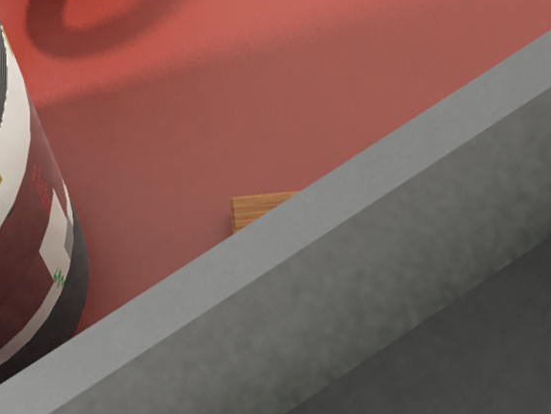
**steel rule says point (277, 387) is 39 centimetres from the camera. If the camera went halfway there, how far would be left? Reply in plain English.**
That comes to 19.5 centimetres.

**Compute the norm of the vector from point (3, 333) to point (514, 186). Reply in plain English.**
The segment joining point (3, 333) and point (514, 186) has a length of 12.2 centimetres.

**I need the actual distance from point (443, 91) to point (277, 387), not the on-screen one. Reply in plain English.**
Measured point to point, point (443, 91) and point (277, 387) are 11.2 centimetres apart.

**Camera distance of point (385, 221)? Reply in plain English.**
Point (385, 221) has a depth from the camera of 30.9 centimetres.

